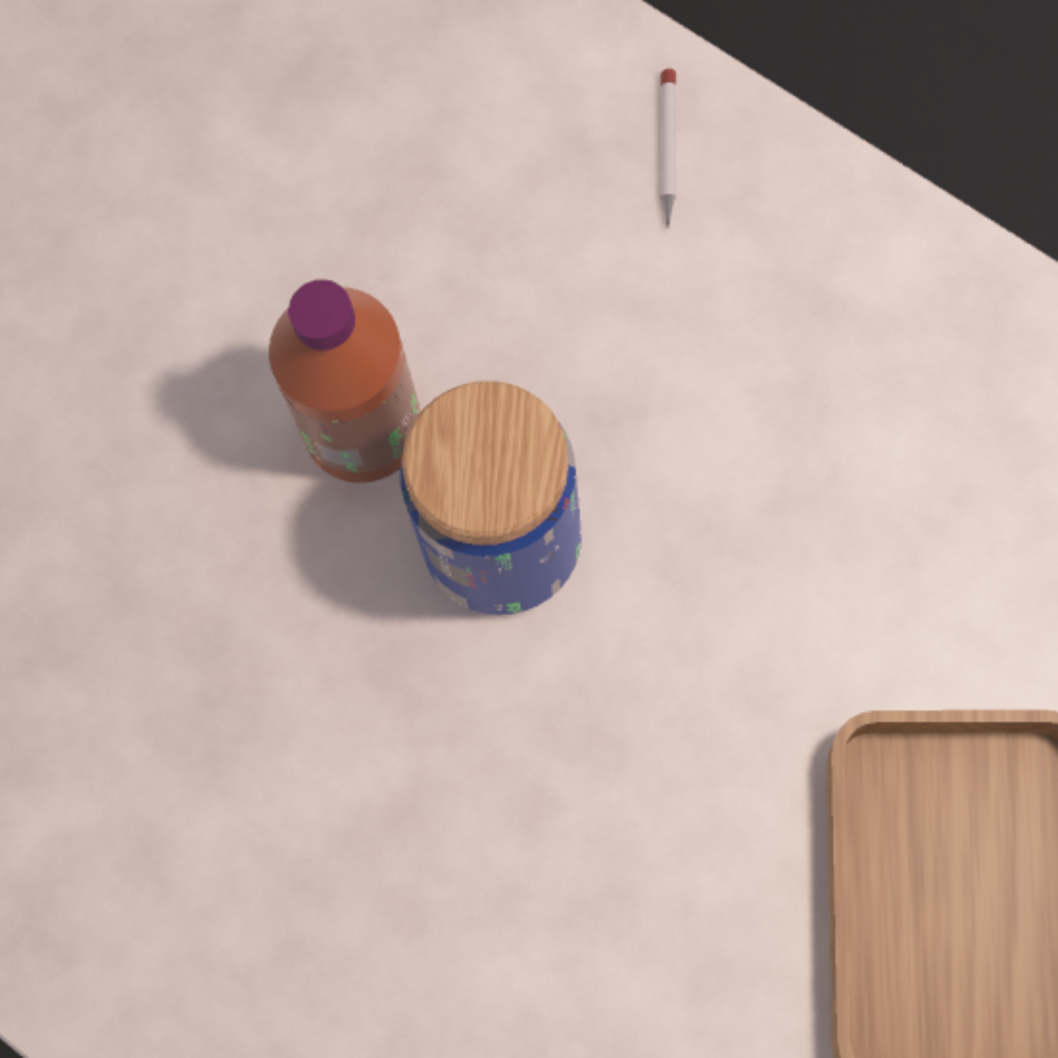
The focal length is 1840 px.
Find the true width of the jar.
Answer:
Somewhere near 8.2 centimetres.
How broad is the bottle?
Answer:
I'd put it at 6.2 centimetres.
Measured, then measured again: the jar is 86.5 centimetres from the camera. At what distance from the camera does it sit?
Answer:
The camera is 86.5 centimetres from the jar.
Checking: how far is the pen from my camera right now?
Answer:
The depth is 101.6 centimetres.
